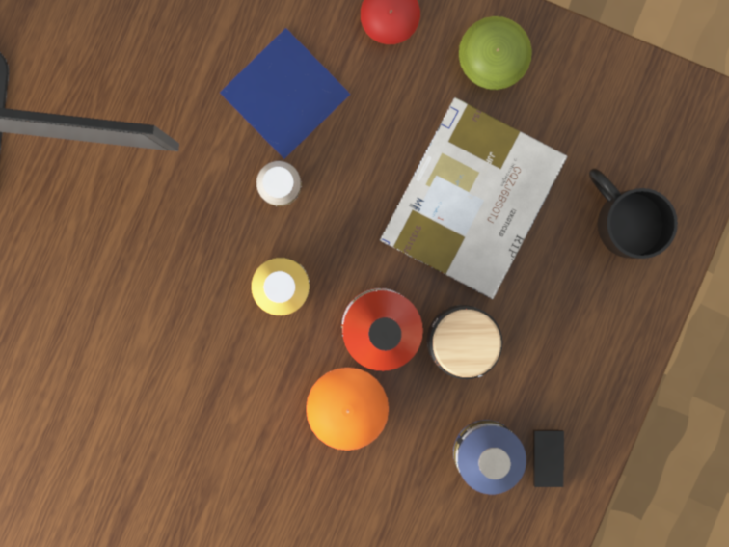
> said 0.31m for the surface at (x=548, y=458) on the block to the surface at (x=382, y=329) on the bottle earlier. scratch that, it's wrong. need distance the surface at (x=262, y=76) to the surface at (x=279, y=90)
about 0.02m
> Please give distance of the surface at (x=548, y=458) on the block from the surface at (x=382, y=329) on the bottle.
about 0.36m
